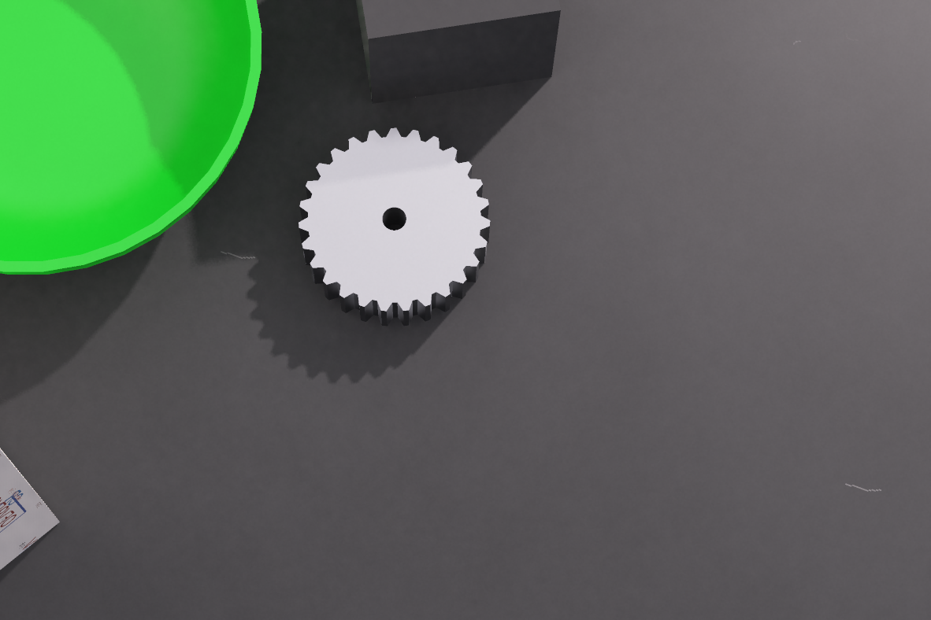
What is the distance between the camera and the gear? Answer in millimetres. About 708 mm from the camera.
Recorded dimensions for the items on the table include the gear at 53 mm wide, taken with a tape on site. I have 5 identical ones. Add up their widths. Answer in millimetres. It works out to 265 mm.
